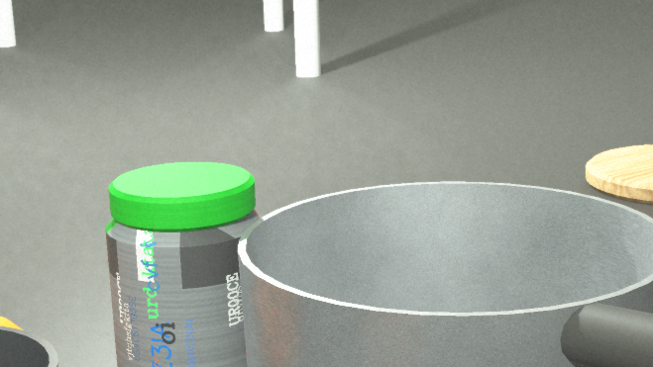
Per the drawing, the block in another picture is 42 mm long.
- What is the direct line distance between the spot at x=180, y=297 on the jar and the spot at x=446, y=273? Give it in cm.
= 13.7
